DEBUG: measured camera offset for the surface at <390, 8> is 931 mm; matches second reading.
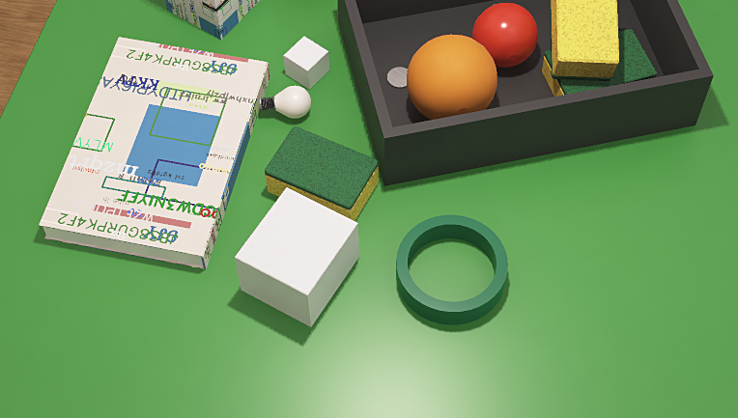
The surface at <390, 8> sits 931 mm from the camera.
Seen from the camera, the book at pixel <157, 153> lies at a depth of 858 mm.
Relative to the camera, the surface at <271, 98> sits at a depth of 885 mm.
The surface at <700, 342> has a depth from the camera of 796 mm.
